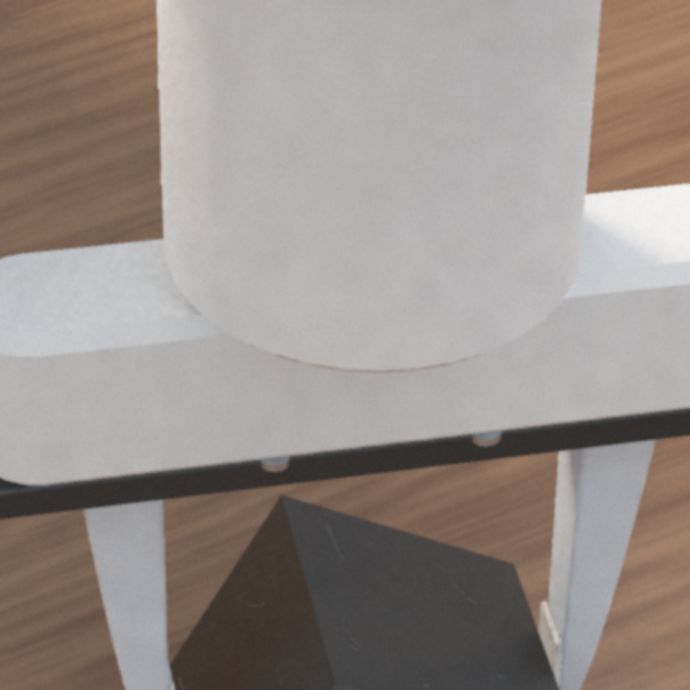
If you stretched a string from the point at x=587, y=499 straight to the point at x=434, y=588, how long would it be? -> From the point at x=587, y=499 to the point at x=434, y=588 it is 0.041 m.
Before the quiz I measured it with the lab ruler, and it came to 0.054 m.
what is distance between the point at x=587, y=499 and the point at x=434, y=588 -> The distance from the point at x=587, y=499 to the point at x=434, y=588 is 0.054 m.
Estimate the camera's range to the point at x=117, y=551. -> The range from the camera to the point at x=117, y=551 is 0.631 m.
